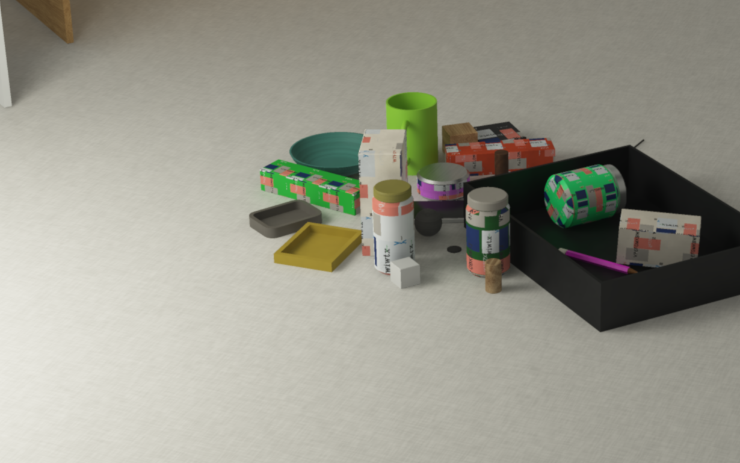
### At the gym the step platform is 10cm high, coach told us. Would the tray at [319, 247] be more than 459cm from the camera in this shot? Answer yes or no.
No.

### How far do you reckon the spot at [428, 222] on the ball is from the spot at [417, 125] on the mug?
Approximately 26cm.

